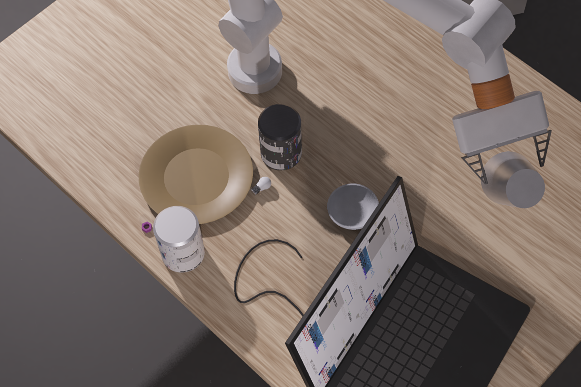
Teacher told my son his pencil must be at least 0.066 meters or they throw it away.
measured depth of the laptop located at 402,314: 1.72 meters.
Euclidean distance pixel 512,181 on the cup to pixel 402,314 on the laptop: 0.29 meters.
